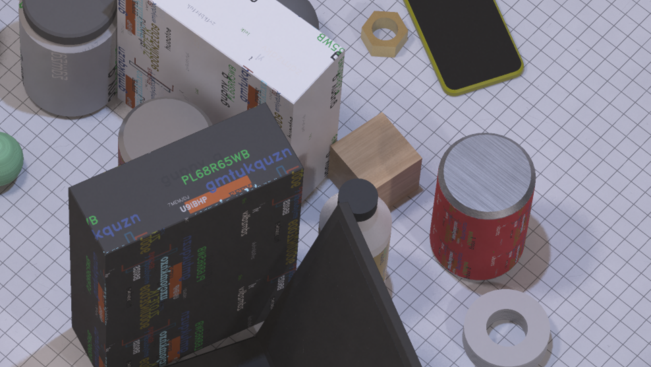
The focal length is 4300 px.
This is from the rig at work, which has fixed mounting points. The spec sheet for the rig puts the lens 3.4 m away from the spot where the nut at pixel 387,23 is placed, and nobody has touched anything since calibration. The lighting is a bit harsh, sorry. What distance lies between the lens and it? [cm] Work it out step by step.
Depth = 340.0 cm (given)
No estimate is needed, so the answer is 340.0 cm.
